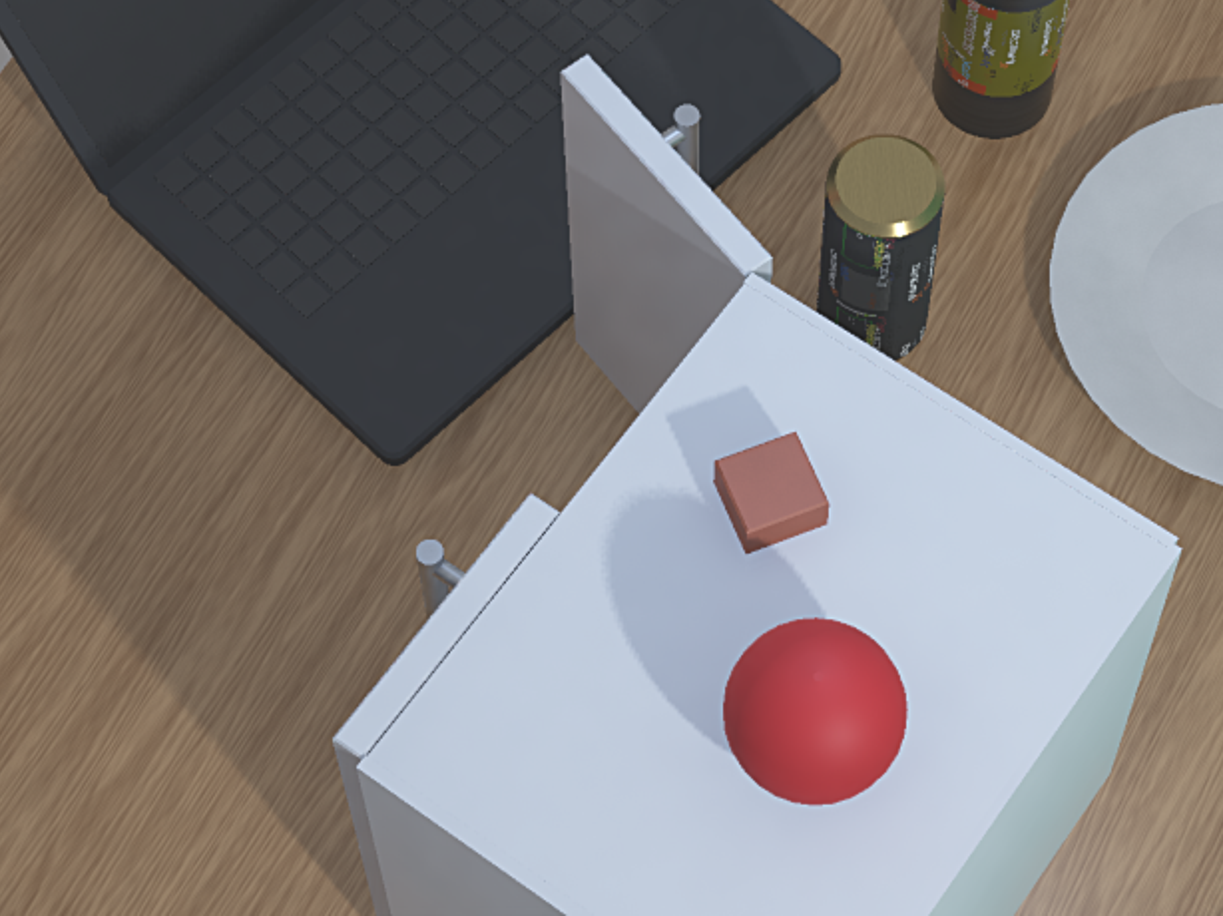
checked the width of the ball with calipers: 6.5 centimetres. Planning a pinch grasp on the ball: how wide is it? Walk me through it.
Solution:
Actual size ≈ 6.5 cm (as stated)
So the width is 6.5 cm.
